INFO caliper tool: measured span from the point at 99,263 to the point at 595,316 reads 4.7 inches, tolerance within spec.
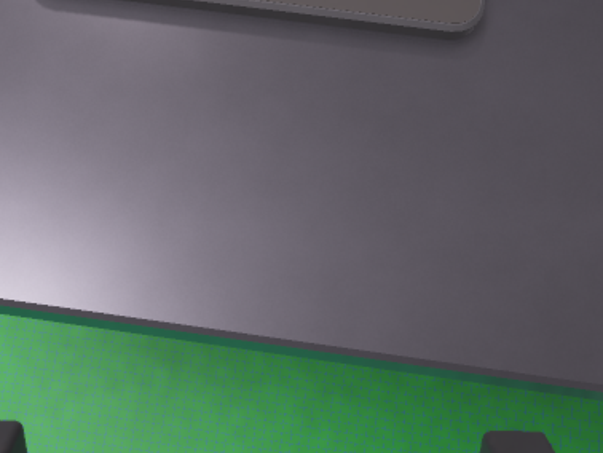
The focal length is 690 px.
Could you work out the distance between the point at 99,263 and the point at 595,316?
4.7 inches.
